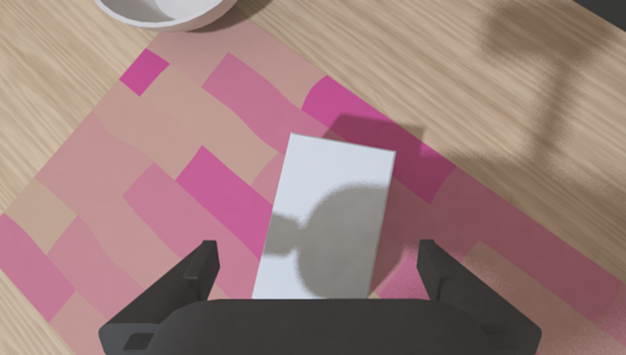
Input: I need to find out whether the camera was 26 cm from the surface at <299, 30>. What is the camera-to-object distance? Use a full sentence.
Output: The z-distance from the camera to the surface at <299, 30> is 23.2 cm.
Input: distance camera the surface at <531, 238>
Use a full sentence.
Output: The depth of the surface at <531, 238> is 19.2 cm.
